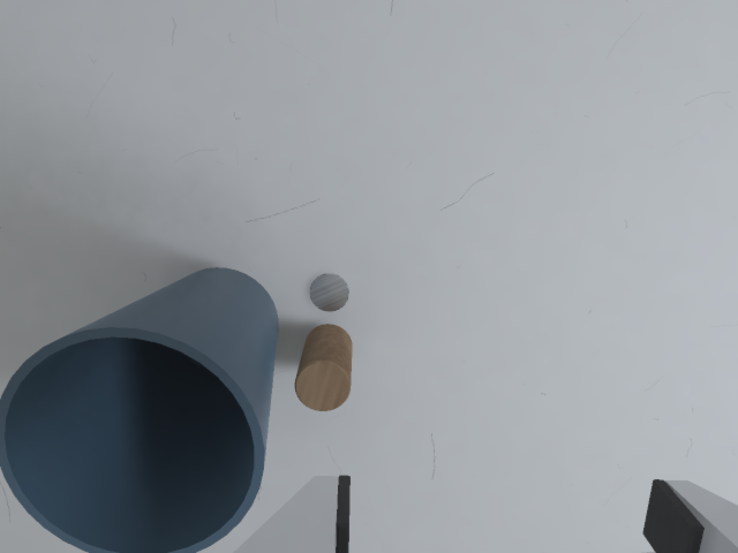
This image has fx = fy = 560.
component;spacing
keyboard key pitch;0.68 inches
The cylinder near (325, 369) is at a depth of 9.3 inches.
